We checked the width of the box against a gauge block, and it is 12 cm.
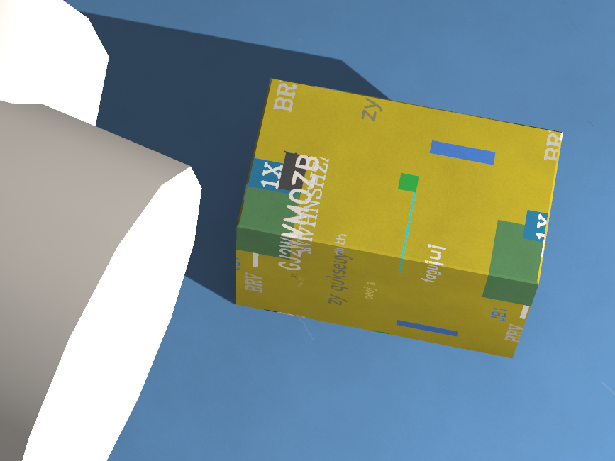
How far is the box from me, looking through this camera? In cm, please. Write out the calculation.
True size ≈ 12.0 cm, as given
Endpoints: (244, 190), (544, 246)
Size in the image = √((544 − 244)² + (246 − 190)²) = 305 px
Focal length ≈ 2110 px
Distance from the camera = focal length × true size / size in the image = 2110 × 12.0 / 305 = 83.0 cm
